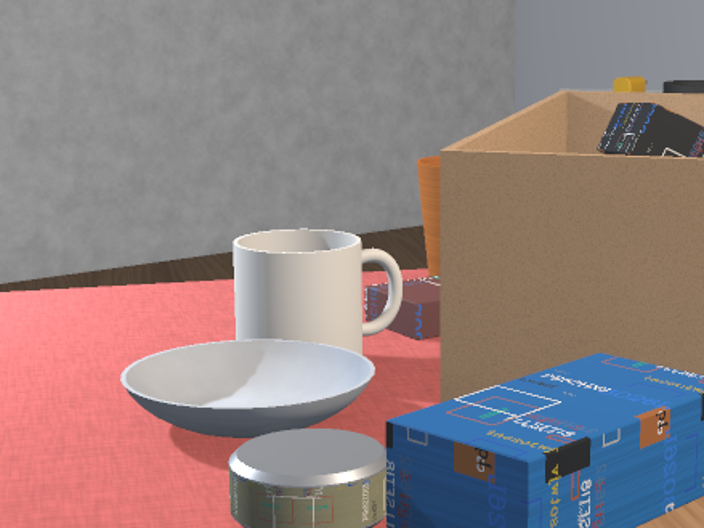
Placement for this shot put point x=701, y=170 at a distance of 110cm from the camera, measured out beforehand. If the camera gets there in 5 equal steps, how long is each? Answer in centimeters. That comes to 22 centimeters.
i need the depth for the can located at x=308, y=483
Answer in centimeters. It's 94.6 centimeters away.
